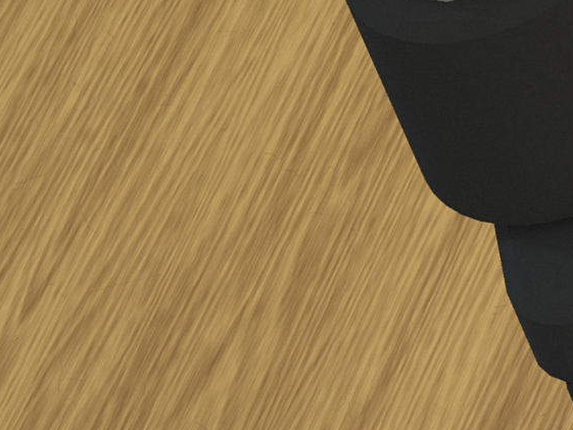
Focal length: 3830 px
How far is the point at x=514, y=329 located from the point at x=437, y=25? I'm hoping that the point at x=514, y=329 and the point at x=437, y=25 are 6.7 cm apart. roughly 56.3 cm
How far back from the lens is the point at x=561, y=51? roughly 75.8 cm
